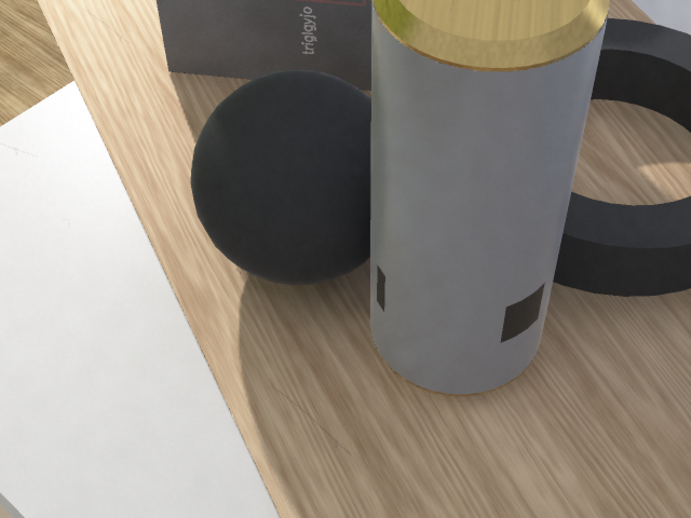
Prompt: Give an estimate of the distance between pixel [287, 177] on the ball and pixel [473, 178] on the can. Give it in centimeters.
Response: around 7.2 centimetres

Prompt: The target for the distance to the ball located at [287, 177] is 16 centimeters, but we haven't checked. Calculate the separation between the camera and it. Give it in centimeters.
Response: around 31.4 centimetres

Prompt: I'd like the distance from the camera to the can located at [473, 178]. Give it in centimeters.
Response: around 25.9 centimetres

